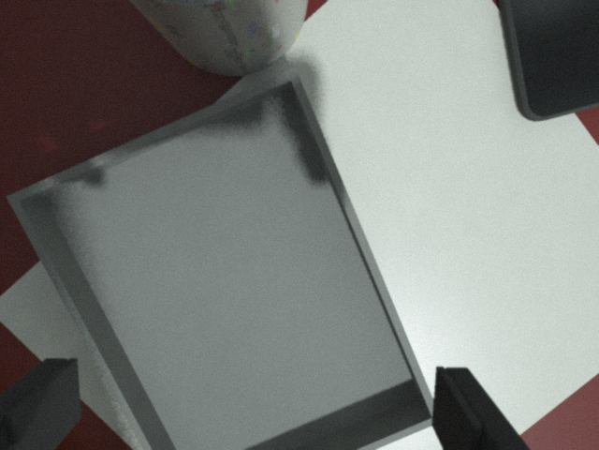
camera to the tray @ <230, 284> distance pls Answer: Roughly 23.6 cm from the viewpoint.
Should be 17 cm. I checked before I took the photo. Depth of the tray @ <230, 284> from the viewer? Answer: According to the information above, 17 cm.
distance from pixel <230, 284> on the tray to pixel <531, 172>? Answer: 12.5 cm
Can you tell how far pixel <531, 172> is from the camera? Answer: It's 17 cm away.
